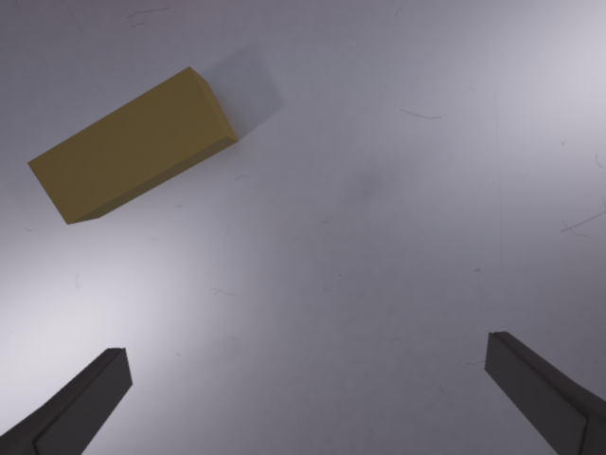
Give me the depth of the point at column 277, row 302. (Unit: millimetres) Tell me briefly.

About 158 millimetres from the camera.

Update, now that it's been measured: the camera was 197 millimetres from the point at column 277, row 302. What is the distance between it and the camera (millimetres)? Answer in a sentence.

No need to estimate: it's 197 millimetres.

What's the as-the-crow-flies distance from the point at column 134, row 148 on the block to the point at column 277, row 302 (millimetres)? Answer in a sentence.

I get 123 millimetres.

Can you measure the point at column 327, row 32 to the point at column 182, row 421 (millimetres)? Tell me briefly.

273 millimetres

